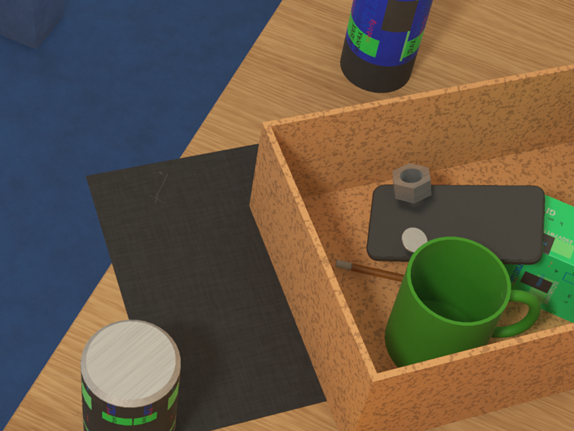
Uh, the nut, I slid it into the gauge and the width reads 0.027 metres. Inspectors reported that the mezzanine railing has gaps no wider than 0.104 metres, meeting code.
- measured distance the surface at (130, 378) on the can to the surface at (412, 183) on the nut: 0.261 metres
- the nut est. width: 0.027 metres
